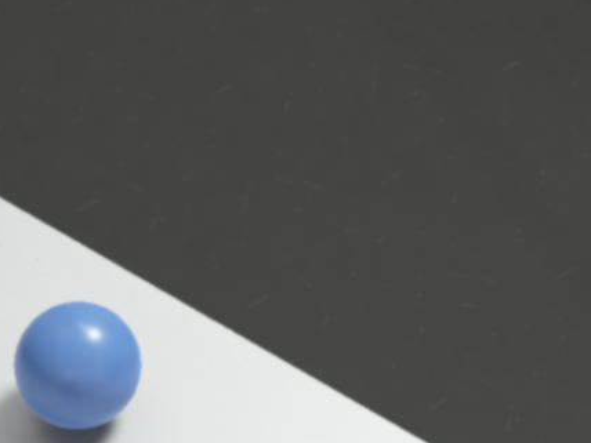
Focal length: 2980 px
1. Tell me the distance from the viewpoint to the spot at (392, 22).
about 244.1 cm
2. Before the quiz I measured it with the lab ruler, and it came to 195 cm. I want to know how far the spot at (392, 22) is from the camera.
195 cm
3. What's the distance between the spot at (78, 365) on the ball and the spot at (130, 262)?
about 107.2 cm
